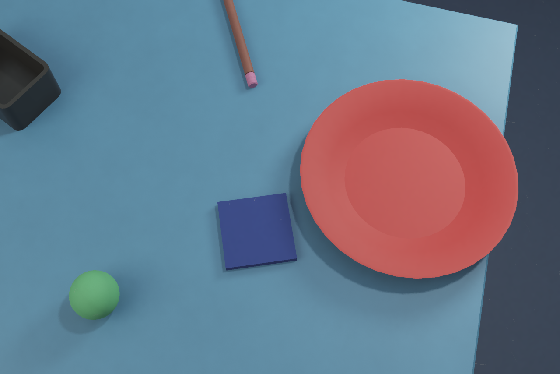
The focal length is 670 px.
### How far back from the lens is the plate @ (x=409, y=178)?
Roughly 65.4 centimeters.

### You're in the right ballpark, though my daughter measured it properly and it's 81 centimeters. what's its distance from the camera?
81 centimeters.

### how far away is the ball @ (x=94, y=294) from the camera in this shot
Roughly 69.8 centimeters.

